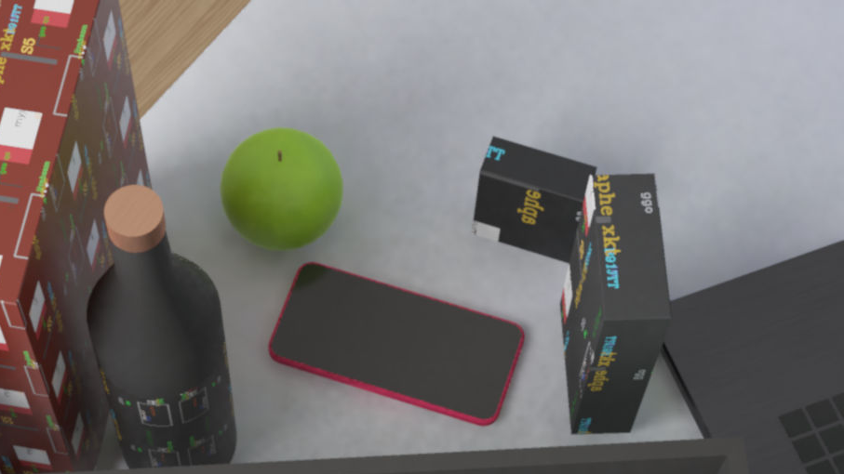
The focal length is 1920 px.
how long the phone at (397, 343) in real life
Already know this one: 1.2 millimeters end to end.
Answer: About 158 millimeters, going by the photo. Is 1.2 millimeters a typo?
